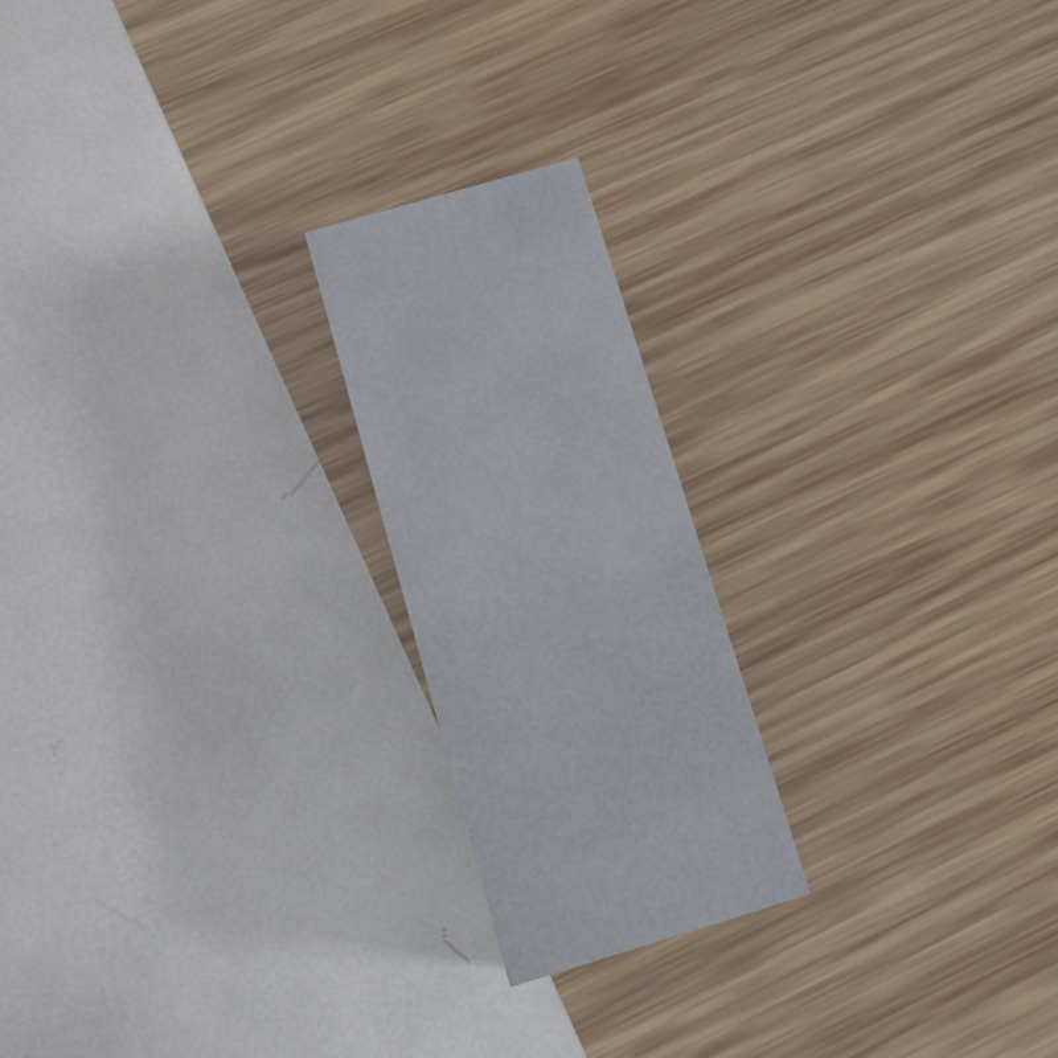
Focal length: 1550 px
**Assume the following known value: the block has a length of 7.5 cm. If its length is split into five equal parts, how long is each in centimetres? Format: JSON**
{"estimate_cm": 1.5}

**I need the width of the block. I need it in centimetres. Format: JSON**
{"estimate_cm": 2.8}

